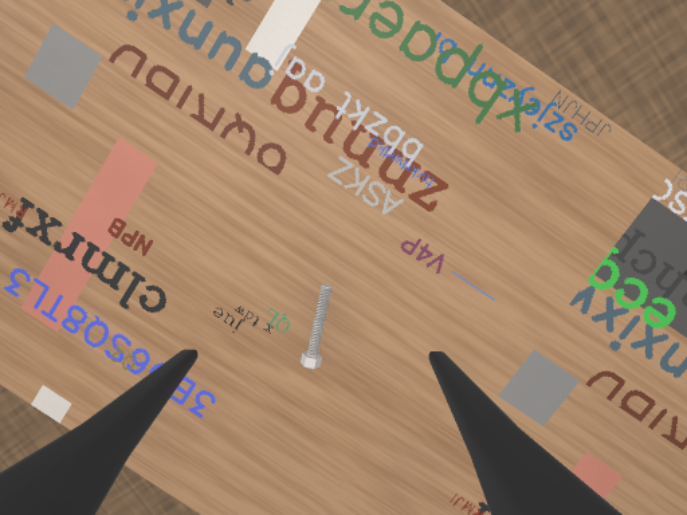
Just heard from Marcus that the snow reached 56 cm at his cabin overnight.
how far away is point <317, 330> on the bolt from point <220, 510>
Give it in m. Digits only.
0.103
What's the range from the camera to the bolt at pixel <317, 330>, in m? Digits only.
0.197
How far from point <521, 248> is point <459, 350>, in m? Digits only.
0.052
